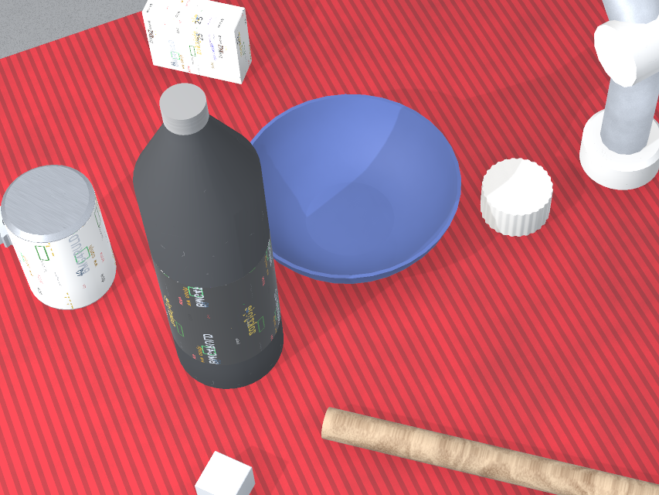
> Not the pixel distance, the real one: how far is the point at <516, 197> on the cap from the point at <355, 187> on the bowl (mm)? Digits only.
142
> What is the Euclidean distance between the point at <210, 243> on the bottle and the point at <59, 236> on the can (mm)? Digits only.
184
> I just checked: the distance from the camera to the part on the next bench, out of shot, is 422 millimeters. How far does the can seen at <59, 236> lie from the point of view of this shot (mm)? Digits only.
1128
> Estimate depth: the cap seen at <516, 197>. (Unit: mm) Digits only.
1223
